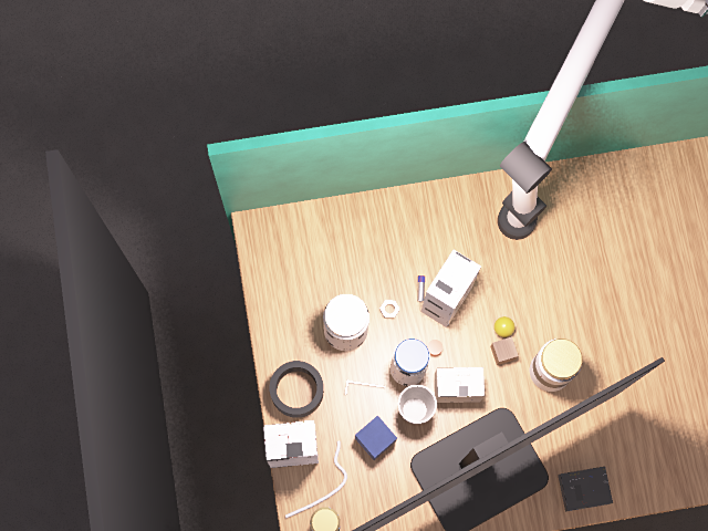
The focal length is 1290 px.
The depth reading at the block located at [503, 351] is 2.42 meters.
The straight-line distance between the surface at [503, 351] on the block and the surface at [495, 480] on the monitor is 0.24 meters.
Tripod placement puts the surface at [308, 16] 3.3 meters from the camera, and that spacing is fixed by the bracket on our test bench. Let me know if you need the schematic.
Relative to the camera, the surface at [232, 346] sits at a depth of 3.09 meters.
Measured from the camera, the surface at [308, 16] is 3.3 meters away.
